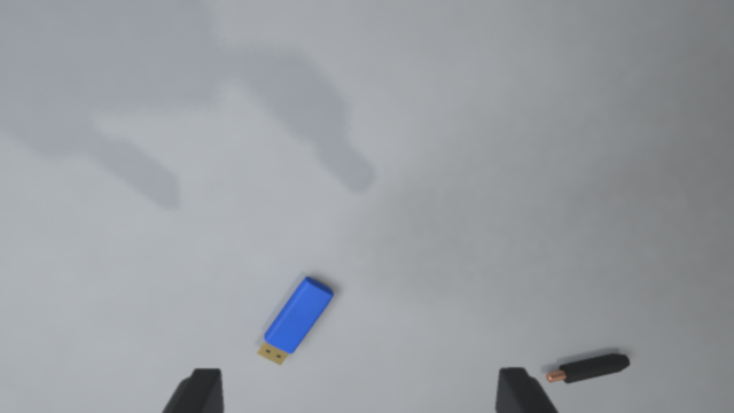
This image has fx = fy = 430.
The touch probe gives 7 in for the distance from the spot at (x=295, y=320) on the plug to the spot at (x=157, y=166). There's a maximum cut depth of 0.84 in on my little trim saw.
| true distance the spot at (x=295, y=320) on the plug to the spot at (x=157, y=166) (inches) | 7 |
